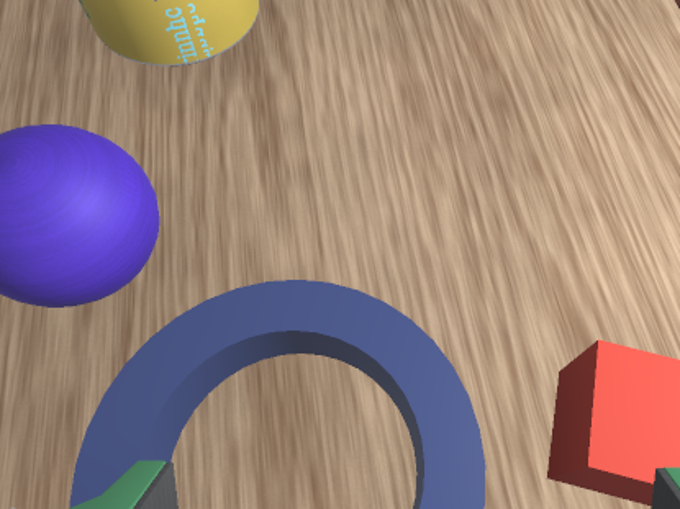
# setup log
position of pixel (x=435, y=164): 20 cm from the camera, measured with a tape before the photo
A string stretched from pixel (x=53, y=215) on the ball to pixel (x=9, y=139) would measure 2.4 cm.
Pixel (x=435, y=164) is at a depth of 20 cm.
